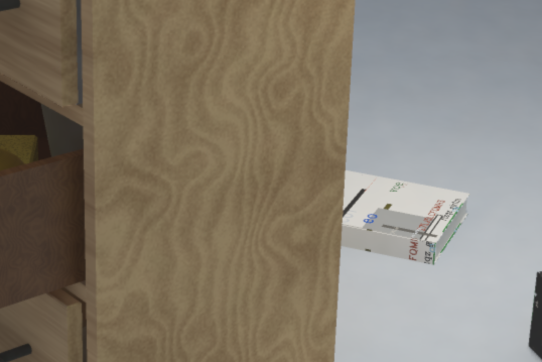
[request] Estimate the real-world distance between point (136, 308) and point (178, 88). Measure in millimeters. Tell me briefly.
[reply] About 160 millimeters apart.
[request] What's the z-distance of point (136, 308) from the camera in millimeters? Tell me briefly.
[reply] About 1050 millimeters.
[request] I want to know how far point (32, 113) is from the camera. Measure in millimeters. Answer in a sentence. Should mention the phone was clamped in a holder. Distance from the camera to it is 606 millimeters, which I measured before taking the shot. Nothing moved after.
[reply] It's 606 millimeters away.
